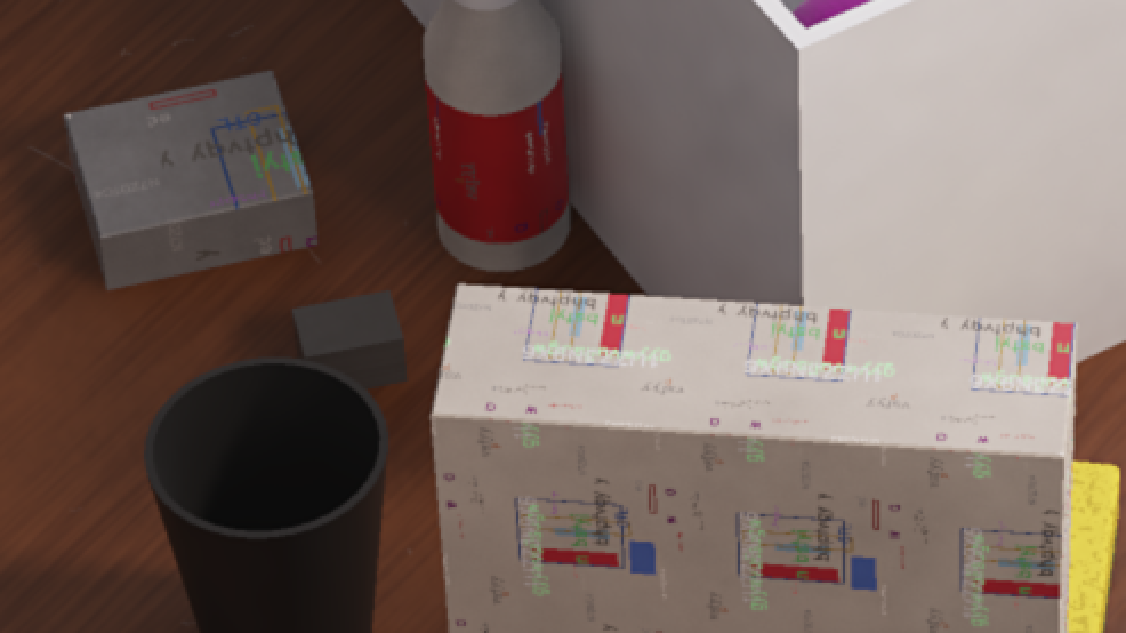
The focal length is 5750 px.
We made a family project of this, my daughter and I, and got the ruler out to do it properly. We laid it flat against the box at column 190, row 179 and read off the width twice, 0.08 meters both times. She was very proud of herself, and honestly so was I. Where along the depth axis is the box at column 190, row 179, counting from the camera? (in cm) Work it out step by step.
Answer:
True size ~ 8.0 cm (as stated)
Edge pixels: (84, 202), (300, 155)
Size in the image = sqrt((300 - 84)**2 + (202 - 155)**2) = 221 px
Distance = focal length * true size / size in the image = 5750 * 8.0 / 221 = 208.1 cm
